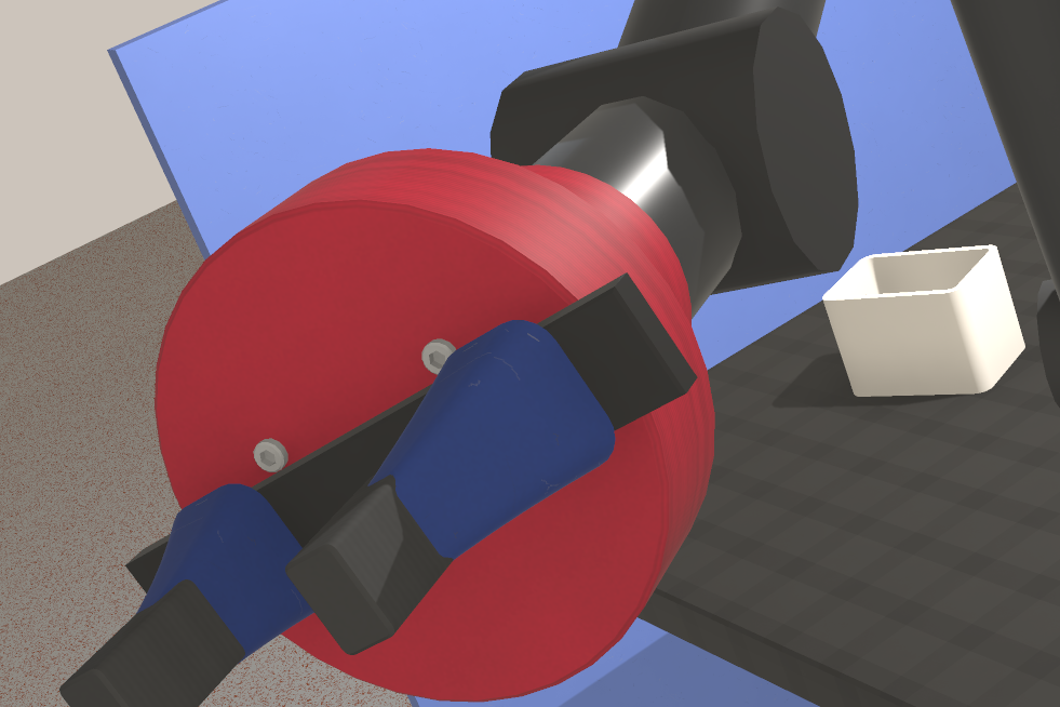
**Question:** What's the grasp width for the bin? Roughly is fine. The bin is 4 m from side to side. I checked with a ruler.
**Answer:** That 4 m doesn't fit this picture. I'd estimate 4 inches.

